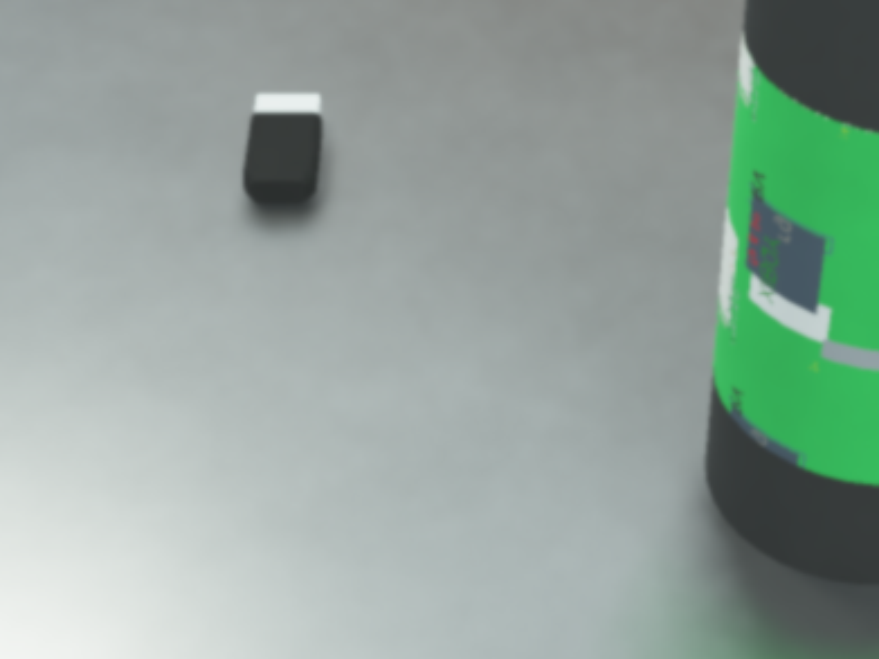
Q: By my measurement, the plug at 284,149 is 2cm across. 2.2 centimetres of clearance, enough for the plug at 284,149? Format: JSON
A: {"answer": true}
